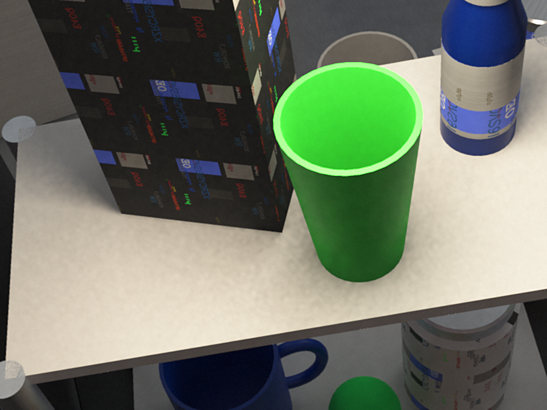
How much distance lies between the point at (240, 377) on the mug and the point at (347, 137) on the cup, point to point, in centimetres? 36.4cm.
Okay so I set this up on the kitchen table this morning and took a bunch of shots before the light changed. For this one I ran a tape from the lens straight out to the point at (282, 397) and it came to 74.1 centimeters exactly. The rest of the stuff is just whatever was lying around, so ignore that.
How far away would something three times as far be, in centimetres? 222.3cm.
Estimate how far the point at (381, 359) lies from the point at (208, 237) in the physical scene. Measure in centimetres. 31.5cm.
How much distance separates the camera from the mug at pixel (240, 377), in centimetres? 80.8cm.
